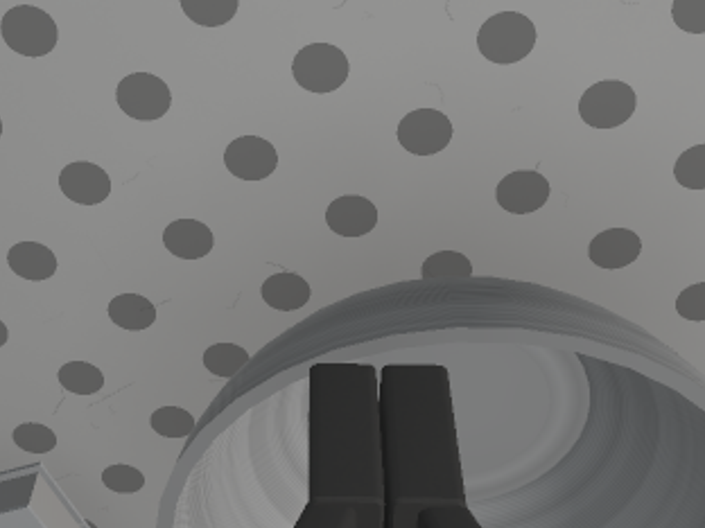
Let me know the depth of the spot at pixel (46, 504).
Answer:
I'd estimate 253 mm.
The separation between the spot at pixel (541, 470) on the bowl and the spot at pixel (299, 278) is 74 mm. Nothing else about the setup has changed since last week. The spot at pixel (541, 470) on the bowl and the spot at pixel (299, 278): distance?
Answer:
That's given as 74 mm.
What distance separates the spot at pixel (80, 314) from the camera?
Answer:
That's 232 mm.
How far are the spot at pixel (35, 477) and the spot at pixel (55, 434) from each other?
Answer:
It comes to 14 mm.
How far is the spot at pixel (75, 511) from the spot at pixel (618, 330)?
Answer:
It comes to 148 mm.
